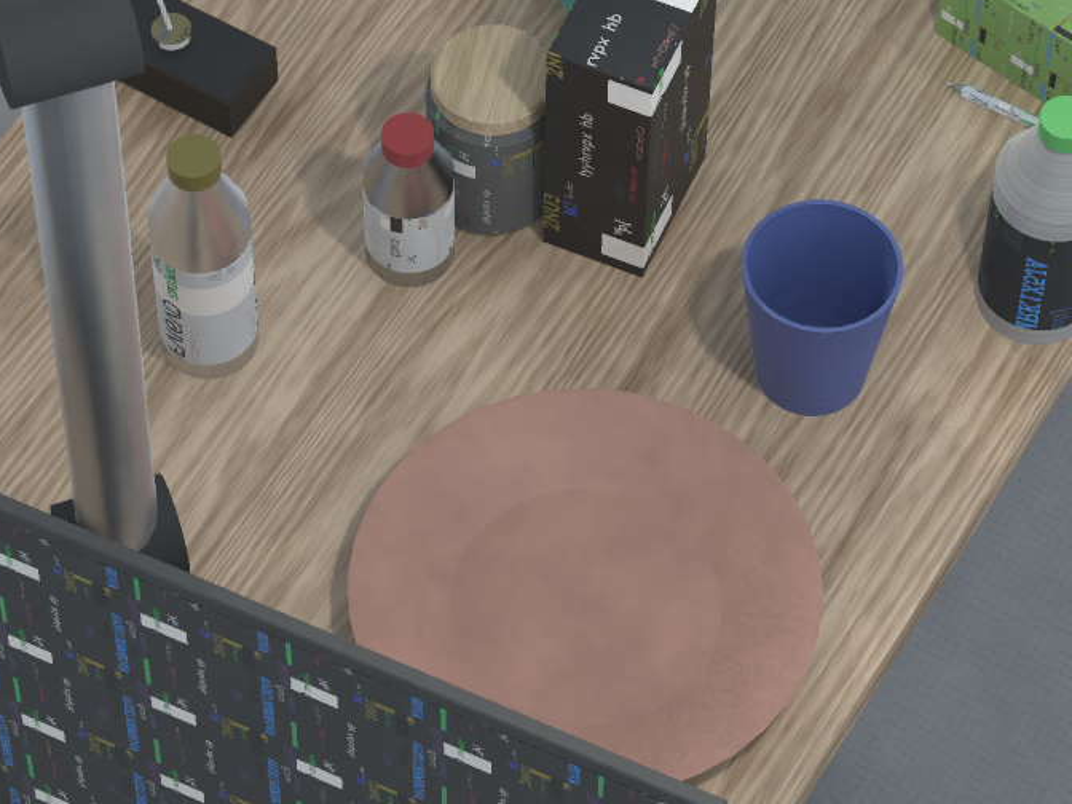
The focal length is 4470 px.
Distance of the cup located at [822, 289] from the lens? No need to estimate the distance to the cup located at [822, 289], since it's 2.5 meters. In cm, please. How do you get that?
Distance ≈ 250.0 cm (as stated)
No estimate is needed, so the answer is 250.0 cm.
